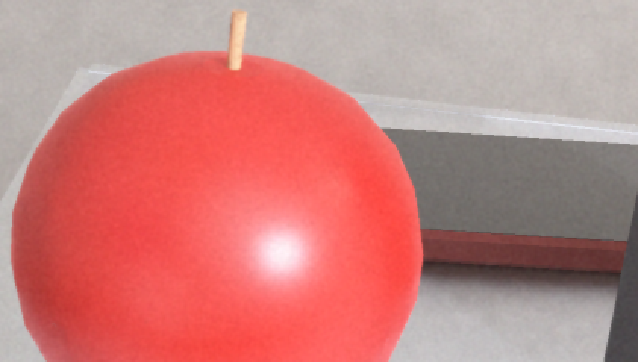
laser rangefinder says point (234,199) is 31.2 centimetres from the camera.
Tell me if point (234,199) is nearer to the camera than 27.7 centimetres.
No
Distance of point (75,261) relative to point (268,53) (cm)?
318.4 centimetres
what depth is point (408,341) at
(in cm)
42.1 centimetres
